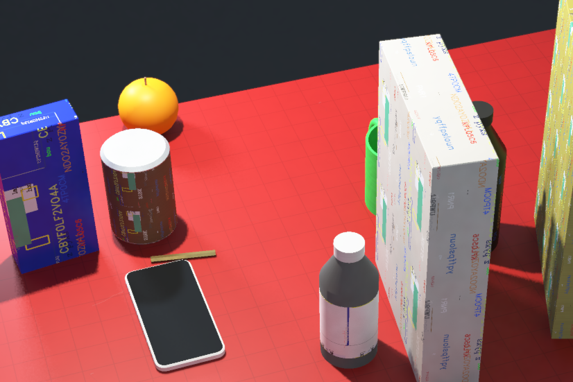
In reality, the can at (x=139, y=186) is 0.07 metres wide.
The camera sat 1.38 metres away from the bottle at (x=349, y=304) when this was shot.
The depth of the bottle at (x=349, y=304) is 1.38 metres.
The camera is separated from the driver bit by 1.56 metres.
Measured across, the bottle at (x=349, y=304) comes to 0.06 metres.
